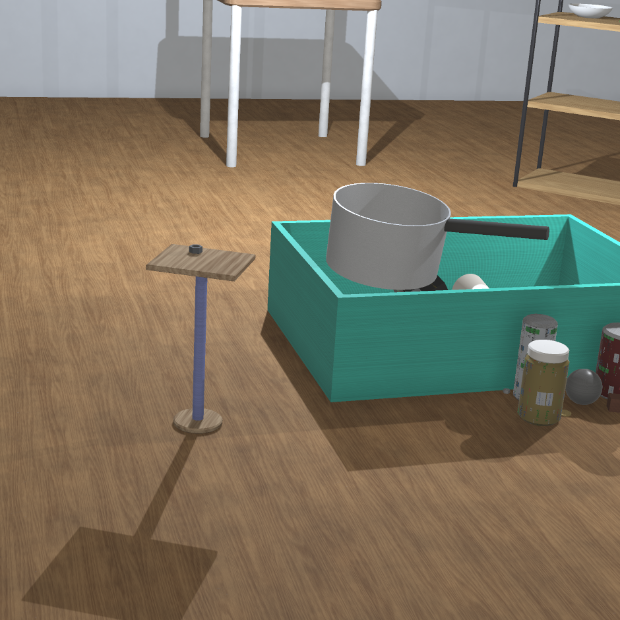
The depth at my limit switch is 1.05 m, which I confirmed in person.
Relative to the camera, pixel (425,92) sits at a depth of 4.3 m.
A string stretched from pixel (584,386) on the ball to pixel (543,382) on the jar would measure 0.11 m.
